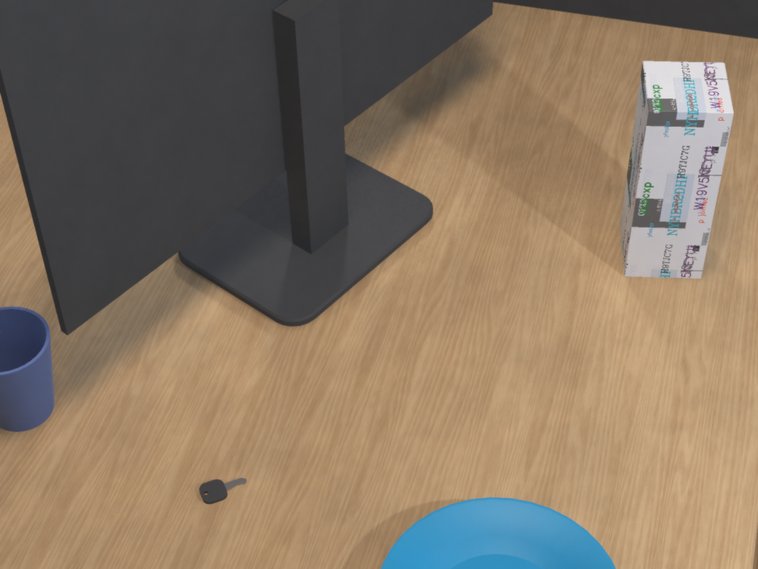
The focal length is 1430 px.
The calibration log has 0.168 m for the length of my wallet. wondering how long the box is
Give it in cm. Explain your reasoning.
Depth ≈ 131.6 cm
Endpoints: (662, 277), (691, 62)
Size in the image = √((691 - 662)² + (277 - 62)²) = 217 px
Real size = depth · size in the image / focal length = 131.6 · 217 / 1430 = 20.0 cm
